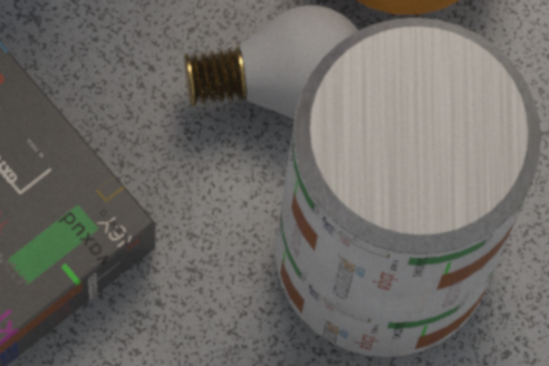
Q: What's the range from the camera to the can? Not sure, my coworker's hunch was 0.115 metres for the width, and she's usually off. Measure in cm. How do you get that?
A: Real span ≈ 6.5 cm
Edge pixels: (292, 140), (509, 233)
Span in the image = √((509 - 292)² + (233 - 140)²) = 236 px
Focal length ≈ 2950 px
Distance = focal length × real span / span in the image = 2950 × 6.5 / 236 = 81.2 cm
